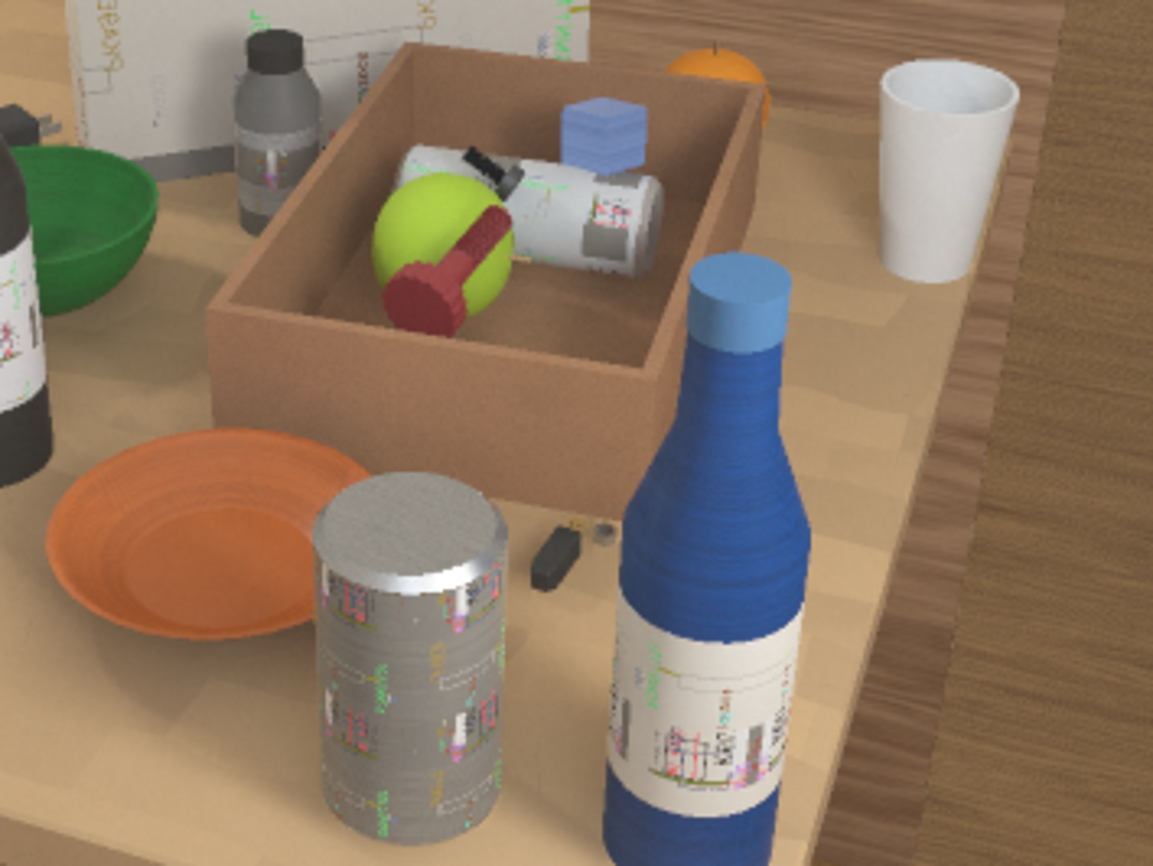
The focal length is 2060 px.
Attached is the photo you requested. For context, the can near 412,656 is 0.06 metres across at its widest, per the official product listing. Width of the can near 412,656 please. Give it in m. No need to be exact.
It's 0.06 metres, as stated.

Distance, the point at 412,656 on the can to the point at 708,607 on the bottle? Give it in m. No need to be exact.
Straight line: 0.1 metres.

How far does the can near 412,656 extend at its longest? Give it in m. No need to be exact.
0.13 metres end to end.

